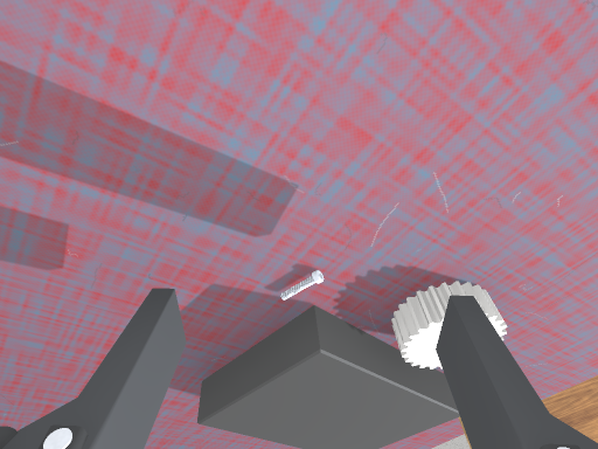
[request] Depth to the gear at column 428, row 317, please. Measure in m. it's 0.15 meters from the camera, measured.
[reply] 0.15
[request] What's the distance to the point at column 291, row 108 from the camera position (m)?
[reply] 0.1
